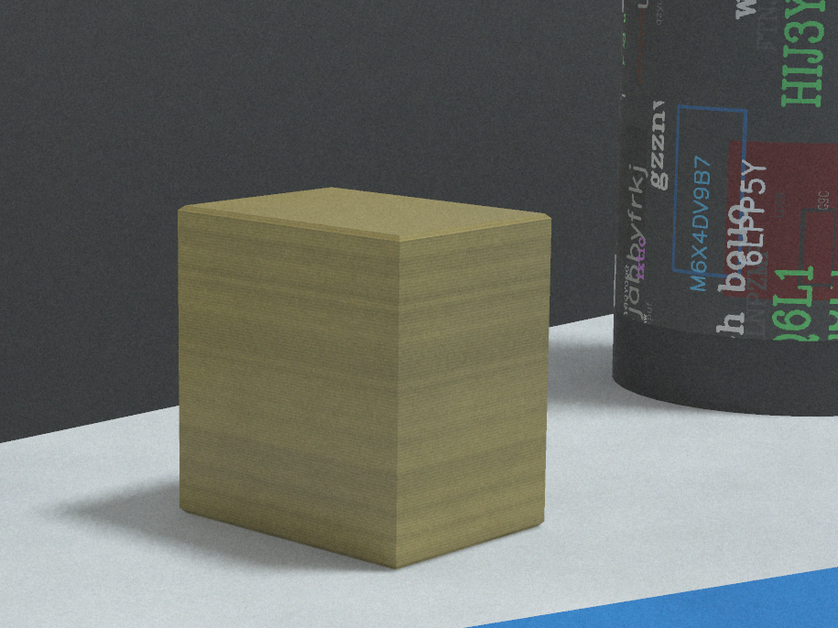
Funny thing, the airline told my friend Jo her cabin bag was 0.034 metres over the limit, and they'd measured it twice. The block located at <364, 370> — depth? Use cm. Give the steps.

Real size ~ 5.9 cm
Opposite edges: (178, 374), (546, 382)
Size in the image = sqrt((546 - 178)**2 + (382 - 374)**2) = 368 px
Focal length ~ 2280 px
Distance = focal length * real size / size in the image = 2280 * 5.9 / 368 = 36.6 cm
